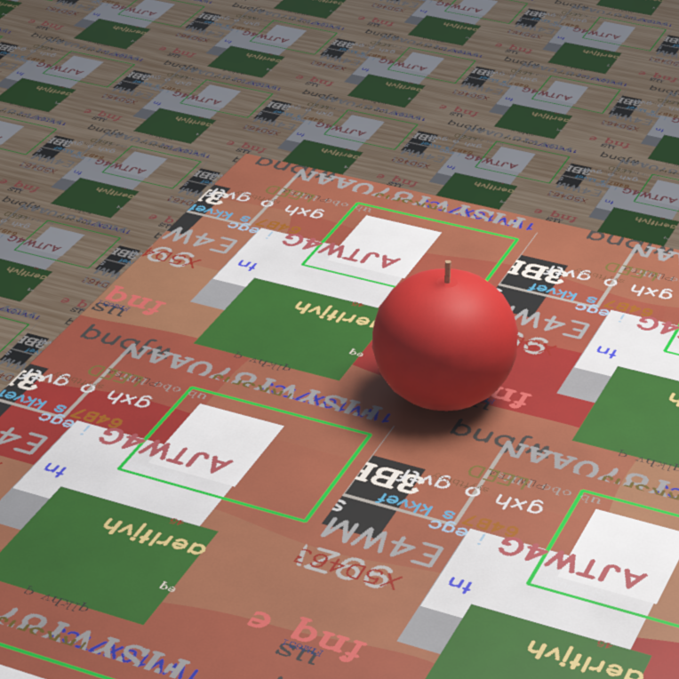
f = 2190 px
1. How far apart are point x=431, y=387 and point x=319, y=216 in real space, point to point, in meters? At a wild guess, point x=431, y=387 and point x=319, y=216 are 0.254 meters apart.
Somewhere around 0.196 meters.
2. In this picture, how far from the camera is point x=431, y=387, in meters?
About 0.927 meters from the camera.
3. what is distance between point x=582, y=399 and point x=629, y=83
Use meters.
I get 1.721 meters.
